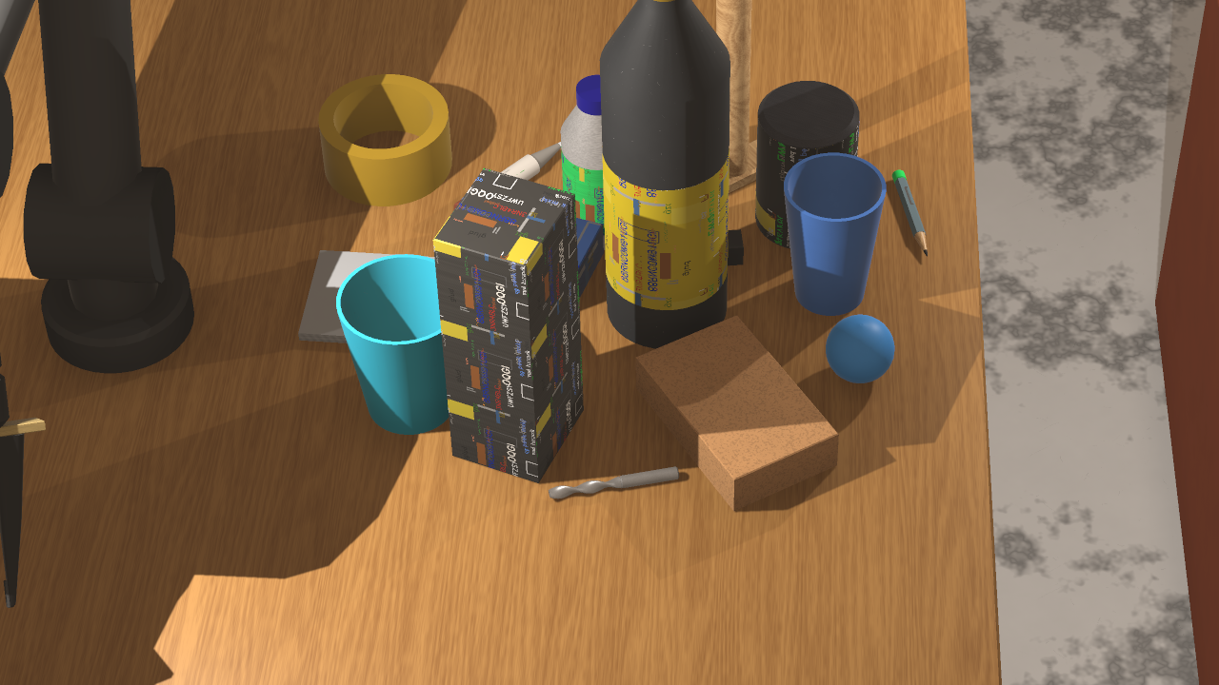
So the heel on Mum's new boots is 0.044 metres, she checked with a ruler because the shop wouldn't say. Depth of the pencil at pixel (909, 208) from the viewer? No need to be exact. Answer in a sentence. Its depth is about 2.1 metres.
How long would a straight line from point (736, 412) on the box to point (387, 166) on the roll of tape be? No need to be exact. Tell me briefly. Estimated: 0.4 metres.
